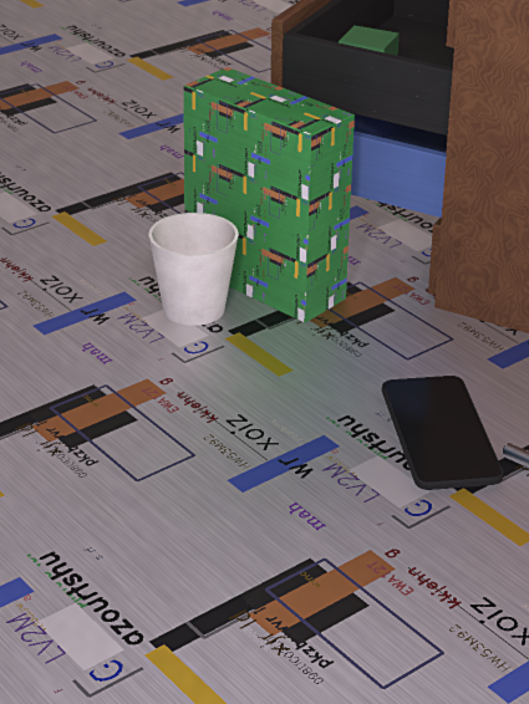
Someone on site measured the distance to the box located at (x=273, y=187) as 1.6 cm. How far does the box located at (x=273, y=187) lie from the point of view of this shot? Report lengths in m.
It looks closer to 1.57 meters, so I'd double-check that 1.6 cm.
